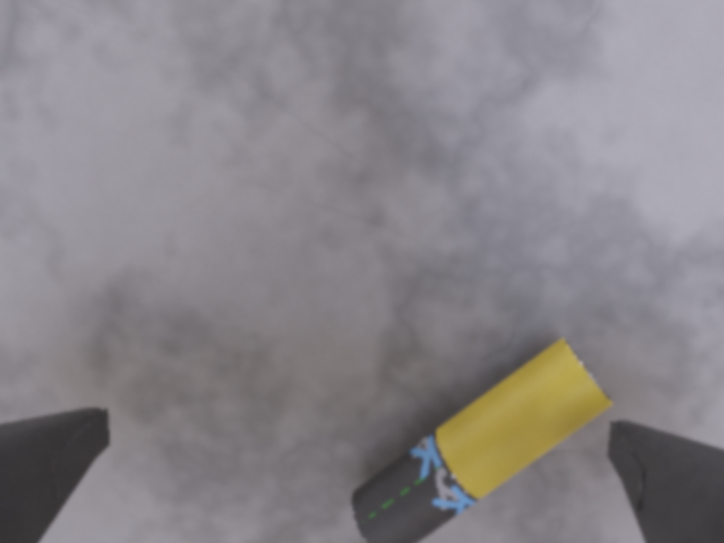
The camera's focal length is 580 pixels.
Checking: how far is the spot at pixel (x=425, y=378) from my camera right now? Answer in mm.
115

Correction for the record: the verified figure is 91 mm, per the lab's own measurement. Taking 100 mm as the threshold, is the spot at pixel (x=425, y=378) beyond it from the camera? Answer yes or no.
No.

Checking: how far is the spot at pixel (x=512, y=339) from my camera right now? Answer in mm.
88

